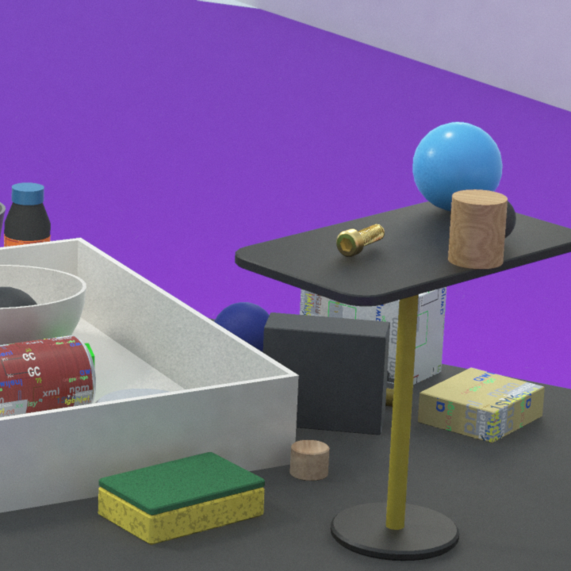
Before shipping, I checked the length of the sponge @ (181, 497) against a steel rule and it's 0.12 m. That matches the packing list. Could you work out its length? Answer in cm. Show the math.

Actual span: about 12.0 cm, as given
So the length is 12.0 cm.
